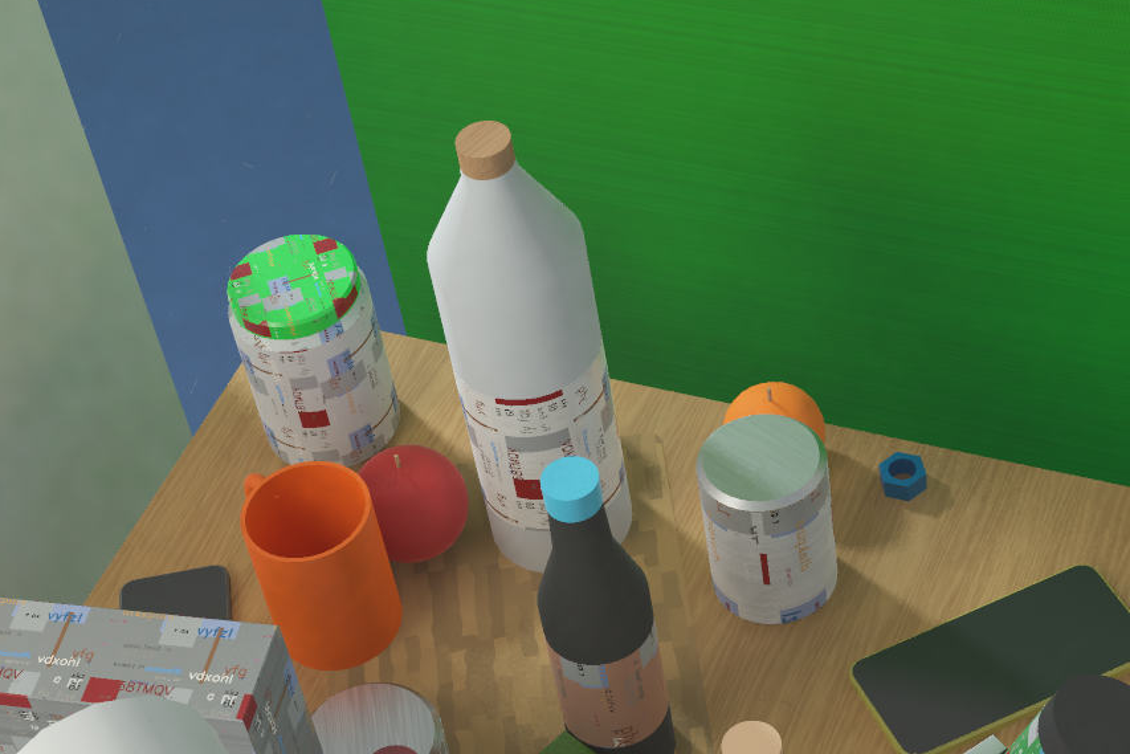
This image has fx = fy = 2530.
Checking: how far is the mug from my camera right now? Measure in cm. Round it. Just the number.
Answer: 146
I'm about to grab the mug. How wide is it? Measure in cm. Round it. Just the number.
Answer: 8
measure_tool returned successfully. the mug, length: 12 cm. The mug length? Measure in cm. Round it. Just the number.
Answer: 12
